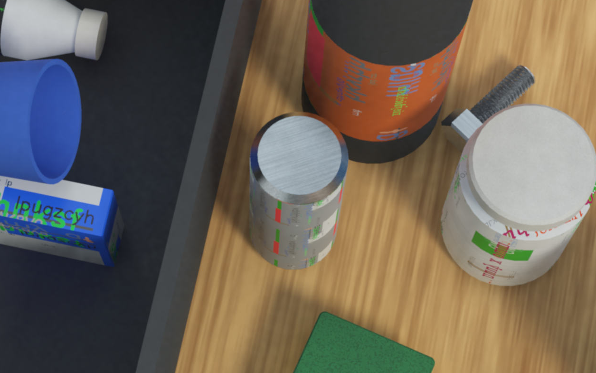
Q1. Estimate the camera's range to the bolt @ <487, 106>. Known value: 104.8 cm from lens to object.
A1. 104.8 cm

